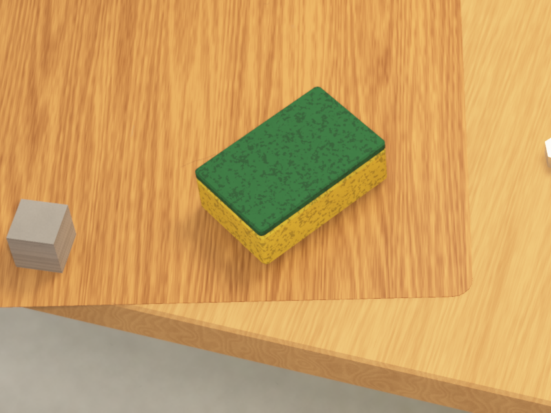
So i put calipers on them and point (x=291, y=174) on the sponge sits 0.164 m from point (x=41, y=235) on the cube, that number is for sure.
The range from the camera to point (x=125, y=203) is 1.207 m.
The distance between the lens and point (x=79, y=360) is 2.059 m.
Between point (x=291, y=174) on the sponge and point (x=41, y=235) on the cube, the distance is 0.164 m.
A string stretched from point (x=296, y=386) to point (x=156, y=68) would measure 0.799 m.
